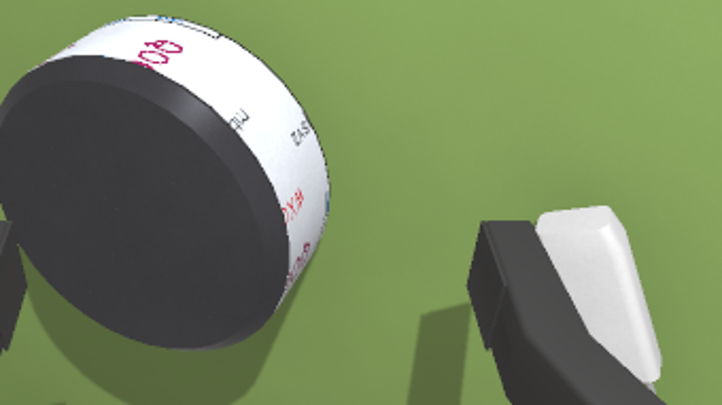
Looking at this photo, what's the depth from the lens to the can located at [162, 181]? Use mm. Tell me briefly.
Roughly 179 mm from the viewpoint.
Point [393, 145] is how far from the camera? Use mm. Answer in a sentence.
It's about 196 mm away.
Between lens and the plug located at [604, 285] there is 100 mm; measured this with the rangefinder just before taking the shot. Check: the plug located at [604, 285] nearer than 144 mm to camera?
Yes
